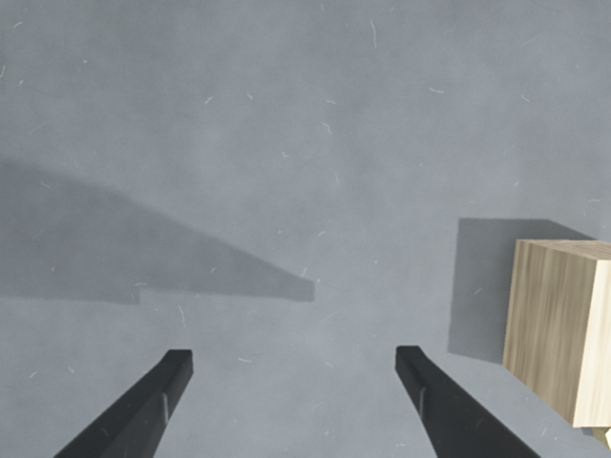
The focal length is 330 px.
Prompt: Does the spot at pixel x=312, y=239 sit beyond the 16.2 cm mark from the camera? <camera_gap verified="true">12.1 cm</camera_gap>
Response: no

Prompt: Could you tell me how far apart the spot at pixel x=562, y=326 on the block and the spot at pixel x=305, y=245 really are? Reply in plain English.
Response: 8.5 cm

